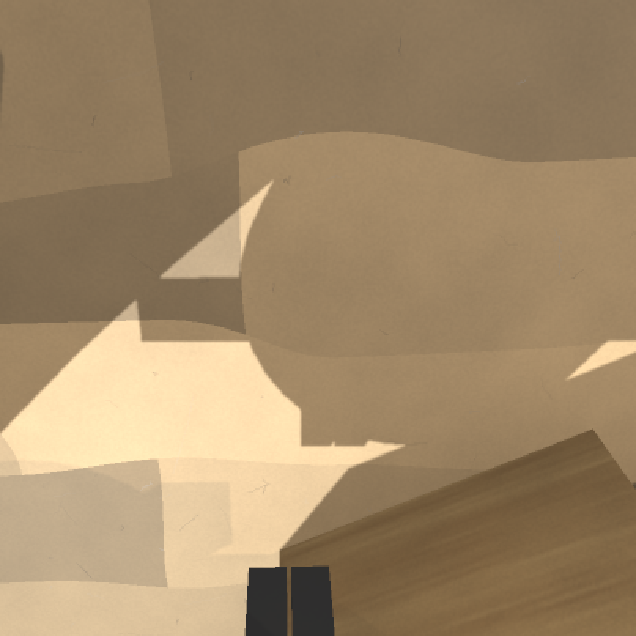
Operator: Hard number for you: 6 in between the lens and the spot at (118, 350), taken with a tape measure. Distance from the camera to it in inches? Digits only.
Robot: 6
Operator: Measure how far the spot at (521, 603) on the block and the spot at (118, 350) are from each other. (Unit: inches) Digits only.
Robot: 4.2
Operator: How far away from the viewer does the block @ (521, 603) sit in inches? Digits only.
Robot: 5.5
